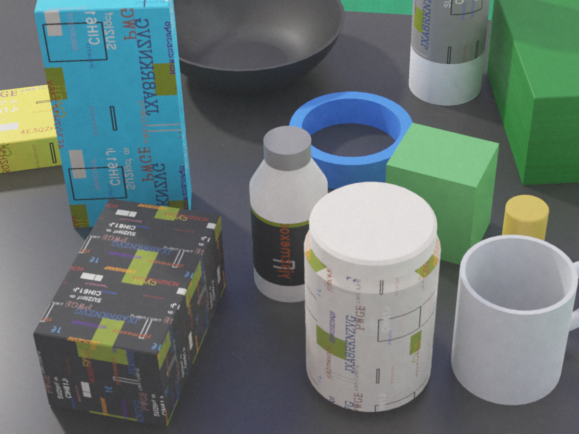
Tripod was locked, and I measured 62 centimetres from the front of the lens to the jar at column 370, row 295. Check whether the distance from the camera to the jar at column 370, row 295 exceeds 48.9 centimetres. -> Yep.
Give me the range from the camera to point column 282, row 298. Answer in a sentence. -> Measured from the camera, point column 282, row 298 is 75.5 centimetres away.
